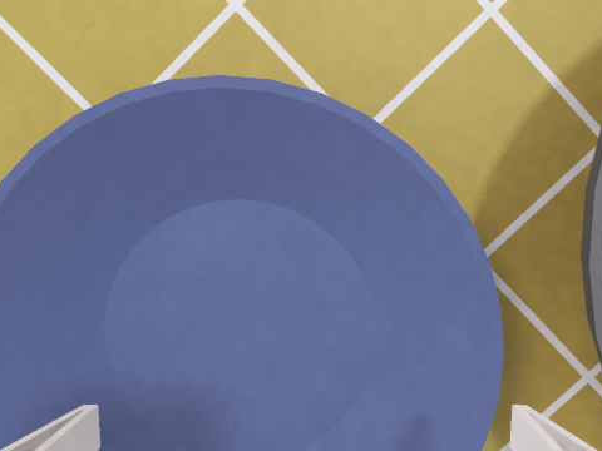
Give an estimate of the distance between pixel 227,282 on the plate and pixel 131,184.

0.039 m

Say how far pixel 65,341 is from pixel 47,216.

0.038 m

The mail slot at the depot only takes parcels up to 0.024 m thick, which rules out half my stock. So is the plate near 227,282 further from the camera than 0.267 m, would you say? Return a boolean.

false

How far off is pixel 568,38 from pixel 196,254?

0.125 m

